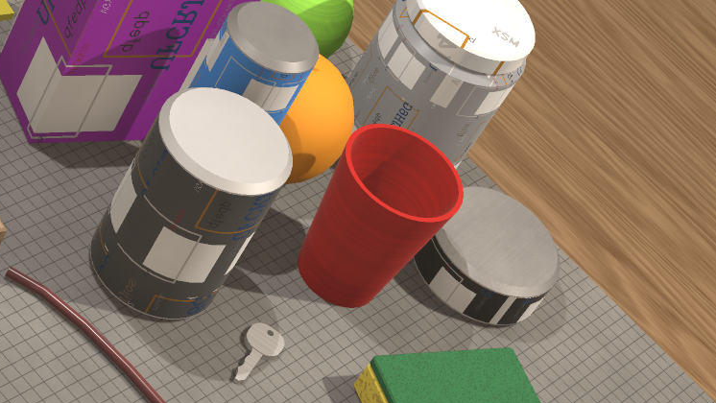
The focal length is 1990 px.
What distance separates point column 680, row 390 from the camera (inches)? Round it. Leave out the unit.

48

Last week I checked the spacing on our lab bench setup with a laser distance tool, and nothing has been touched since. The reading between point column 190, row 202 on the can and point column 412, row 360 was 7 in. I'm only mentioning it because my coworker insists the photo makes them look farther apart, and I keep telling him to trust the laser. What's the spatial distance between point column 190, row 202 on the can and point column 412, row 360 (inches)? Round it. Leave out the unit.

7

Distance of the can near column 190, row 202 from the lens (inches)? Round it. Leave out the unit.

42

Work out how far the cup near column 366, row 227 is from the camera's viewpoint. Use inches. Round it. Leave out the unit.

45

